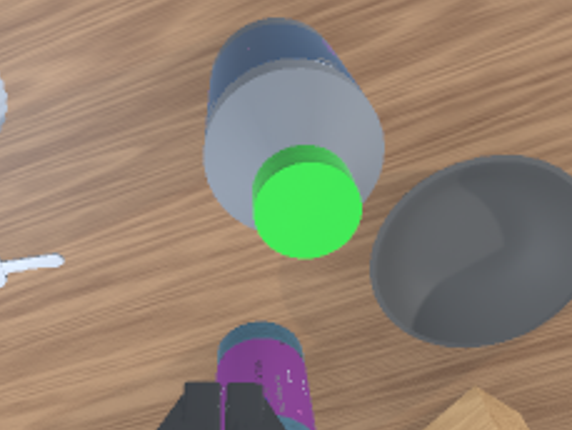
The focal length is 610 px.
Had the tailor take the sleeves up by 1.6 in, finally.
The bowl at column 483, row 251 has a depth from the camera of 13 in.
